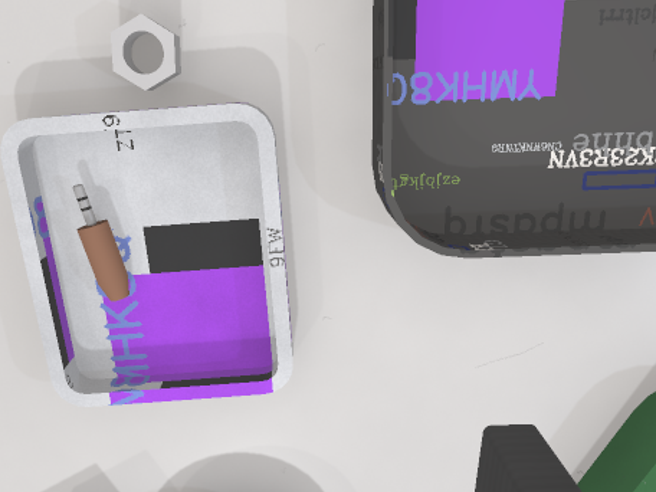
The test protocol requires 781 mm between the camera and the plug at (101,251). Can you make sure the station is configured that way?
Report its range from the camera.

Approximately 189 mm.

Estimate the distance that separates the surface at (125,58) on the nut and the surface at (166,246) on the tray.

Approximately 63 mm.

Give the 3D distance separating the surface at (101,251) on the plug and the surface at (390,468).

Approximately 143 mm.

